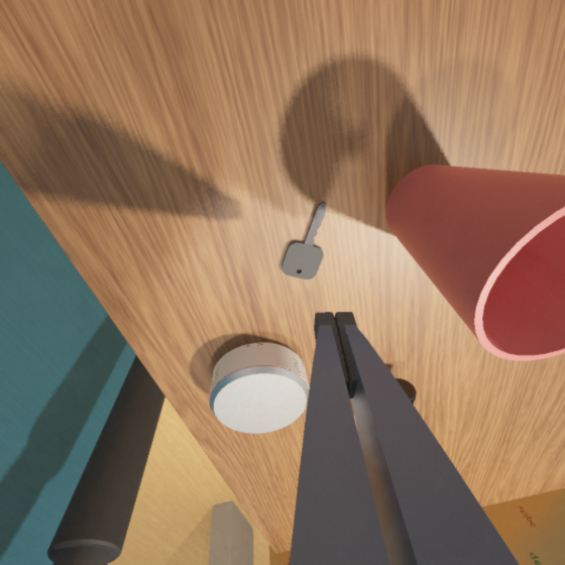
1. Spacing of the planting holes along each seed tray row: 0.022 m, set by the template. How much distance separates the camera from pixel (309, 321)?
Roughly 0.243 m.
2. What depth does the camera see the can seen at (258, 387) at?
Roughly 0.227 m.
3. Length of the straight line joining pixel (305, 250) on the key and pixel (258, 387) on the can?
Roughly 0.114 m.
